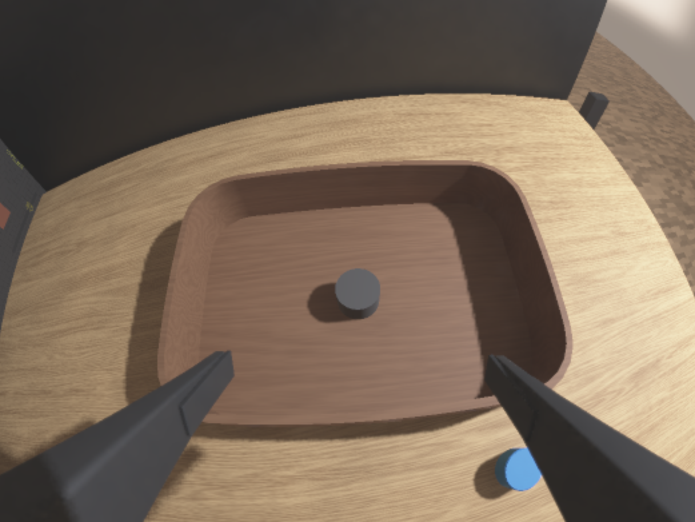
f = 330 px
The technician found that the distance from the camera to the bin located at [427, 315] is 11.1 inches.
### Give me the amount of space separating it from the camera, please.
11.1 inches

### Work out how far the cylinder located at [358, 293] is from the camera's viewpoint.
10.6 inches

